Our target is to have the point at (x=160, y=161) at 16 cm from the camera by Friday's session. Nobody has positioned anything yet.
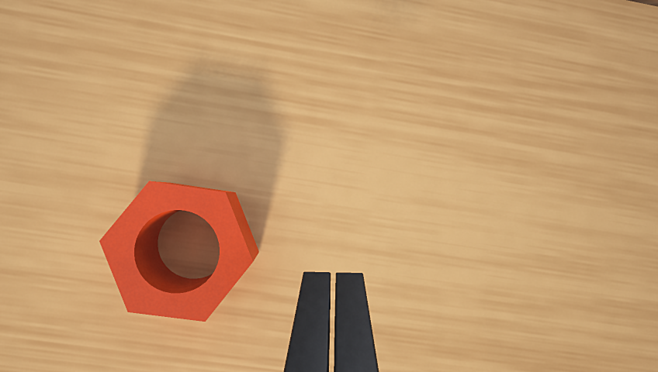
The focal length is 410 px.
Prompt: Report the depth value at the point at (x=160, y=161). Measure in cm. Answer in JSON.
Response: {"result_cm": 13.9}

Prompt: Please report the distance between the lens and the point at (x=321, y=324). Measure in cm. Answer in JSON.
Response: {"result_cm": 7.5}

